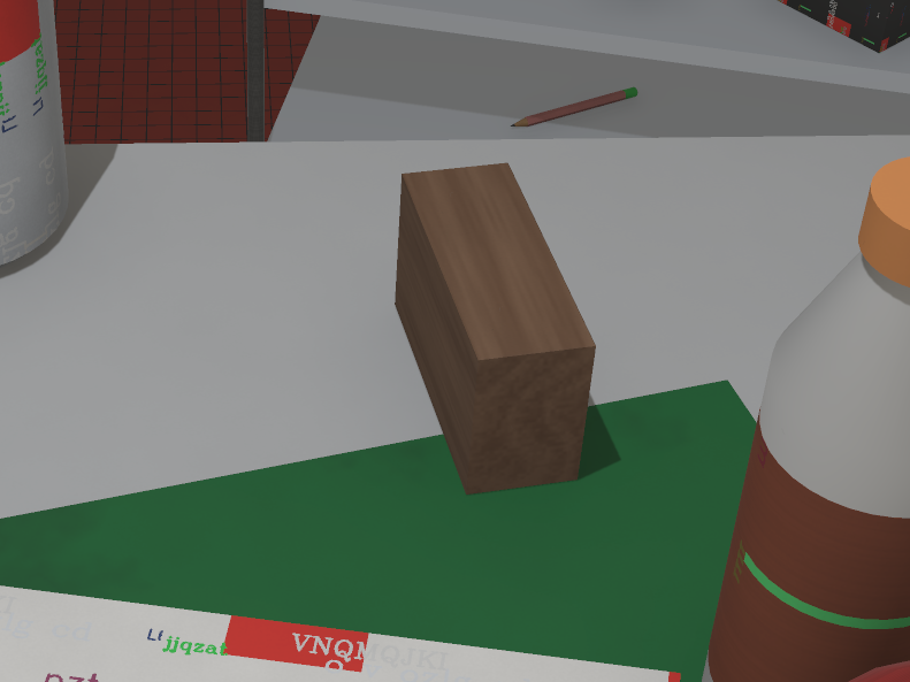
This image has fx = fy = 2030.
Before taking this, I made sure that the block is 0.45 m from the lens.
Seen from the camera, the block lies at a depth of 0.45 m.
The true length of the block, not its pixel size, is 0.082 m.
